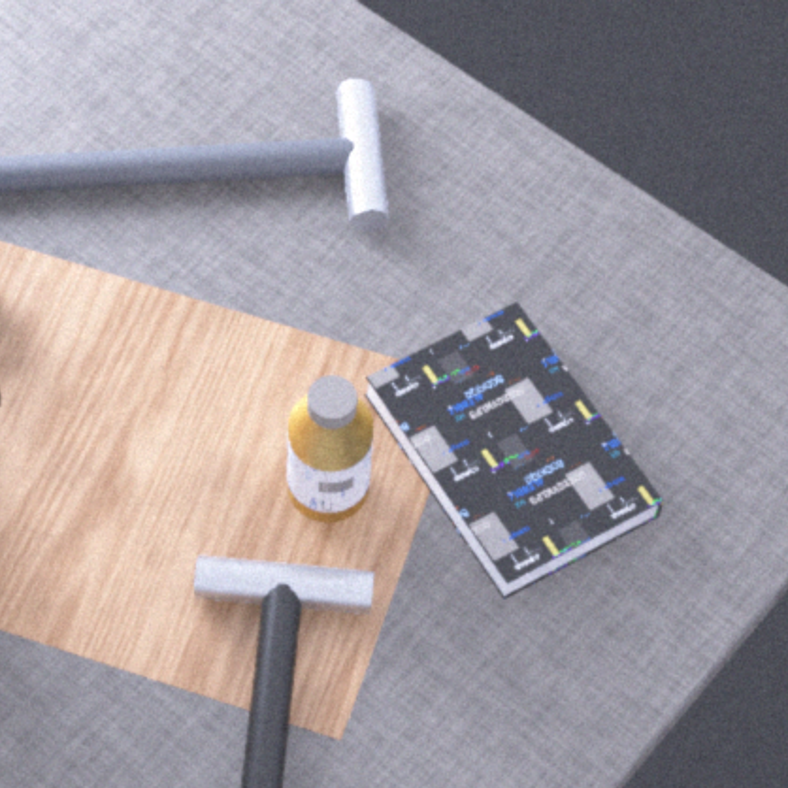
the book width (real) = 12 cm
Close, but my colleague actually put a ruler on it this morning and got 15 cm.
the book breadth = 15 cm
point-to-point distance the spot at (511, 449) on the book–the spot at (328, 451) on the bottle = 17 cm
